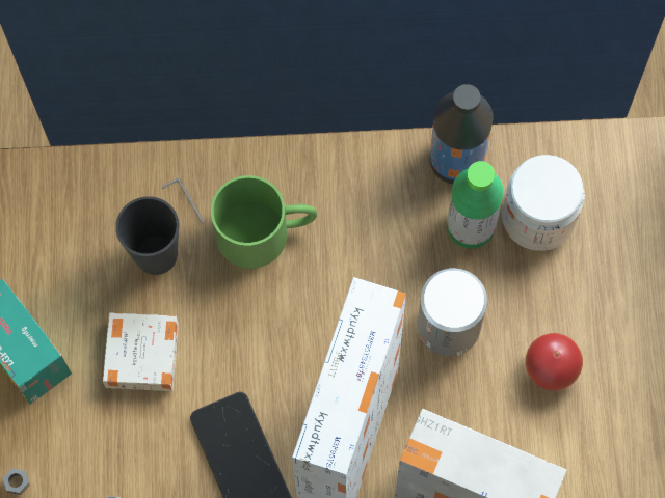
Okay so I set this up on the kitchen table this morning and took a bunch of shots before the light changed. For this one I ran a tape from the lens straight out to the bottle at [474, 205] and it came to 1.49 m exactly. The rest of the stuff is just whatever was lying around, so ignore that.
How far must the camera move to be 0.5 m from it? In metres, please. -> 0.99 m
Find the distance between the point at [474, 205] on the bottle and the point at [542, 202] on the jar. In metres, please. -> ~0.06 m
